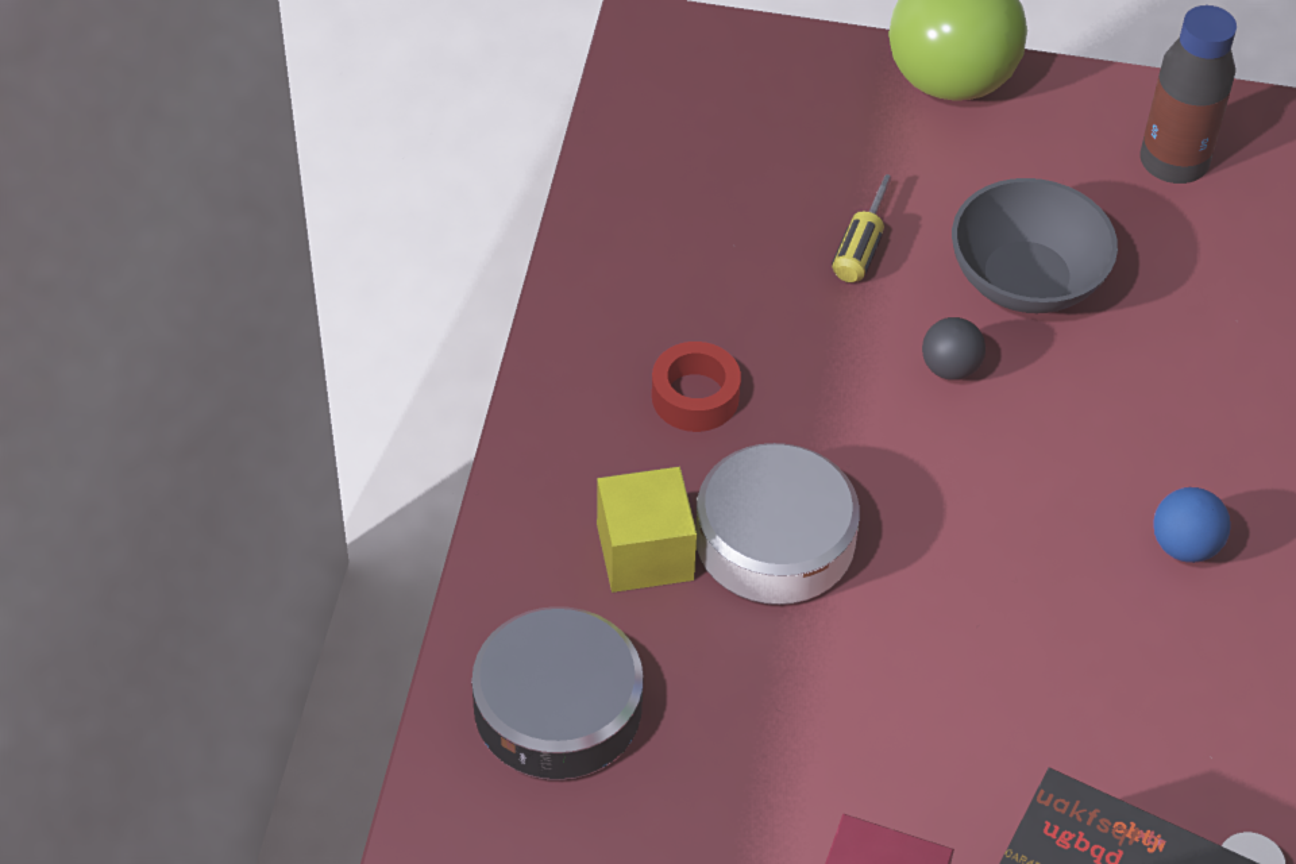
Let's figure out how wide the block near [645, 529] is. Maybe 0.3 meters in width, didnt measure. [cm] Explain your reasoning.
Depth ≈ 134.1 cm
Edge pixels: (600, 535), (693, 522)
Apparent size = √((693 − 600)² + (535 − 522)²) = 94 px
Focal length ≈ 2610 px
Real size = depth × apparent size / focal length = 134.1 × 94 / 2610 = 4.8 cm
